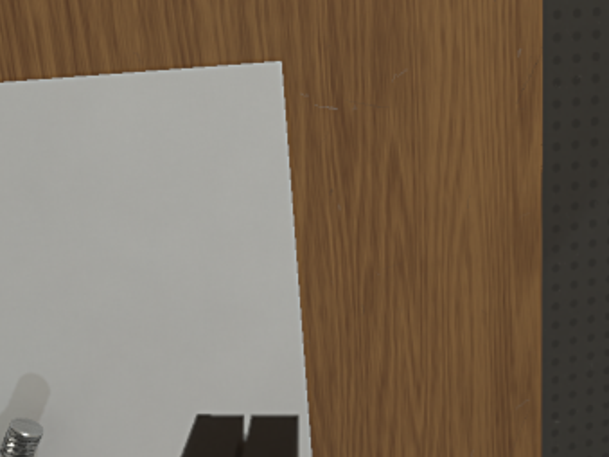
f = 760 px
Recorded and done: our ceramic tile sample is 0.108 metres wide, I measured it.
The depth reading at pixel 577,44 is 1.144 metres.
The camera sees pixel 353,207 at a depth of 0.331 metres.
